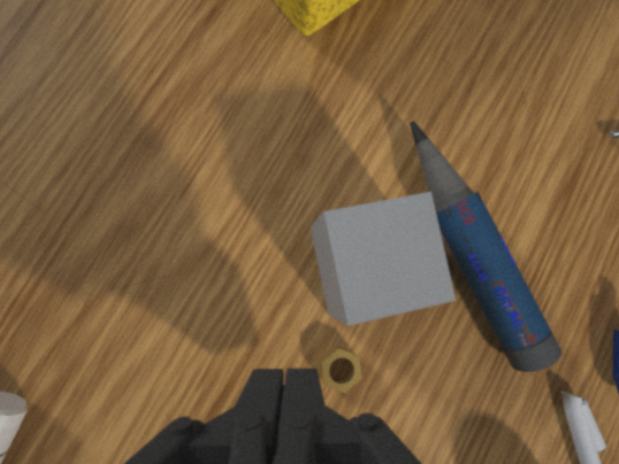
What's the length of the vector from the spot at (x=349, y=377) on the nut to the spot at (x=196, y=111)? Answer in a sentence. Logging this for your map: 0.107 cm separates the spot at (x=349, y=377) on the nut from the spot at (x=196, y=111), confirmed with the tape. About 0.107 metres, going by the photo. Is 0.107 cm a typo?
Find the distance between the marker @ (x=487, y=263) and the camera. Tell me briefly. Around 0.13 metres.
